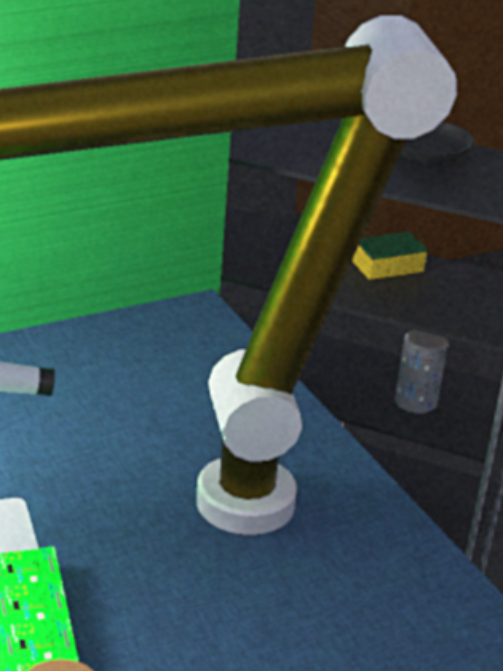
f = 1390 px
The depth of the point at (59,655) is 1.4m.
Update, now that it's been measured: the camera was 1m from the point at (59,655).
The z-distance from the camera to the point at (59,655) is 1m.
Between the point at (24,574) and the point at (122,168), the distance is 0.5m.
